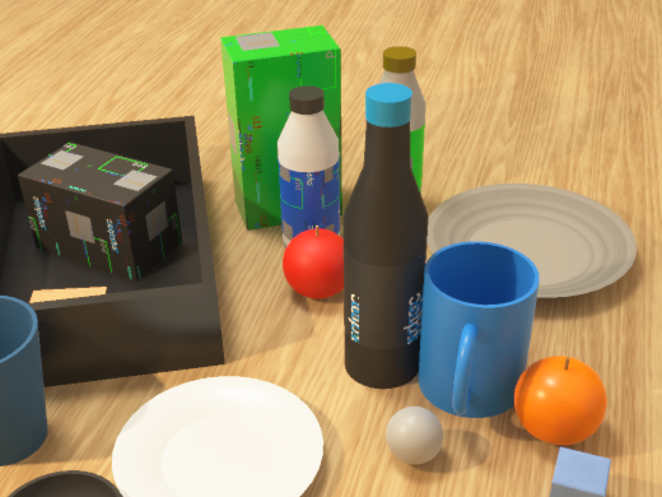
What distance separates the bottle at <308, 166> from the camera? About 78.7 cm.
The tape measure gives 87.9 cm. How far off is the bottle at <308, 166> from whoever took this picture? 87.9 cm.
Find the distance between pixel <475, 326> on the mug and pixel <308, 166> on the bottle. About 27.1 cm.
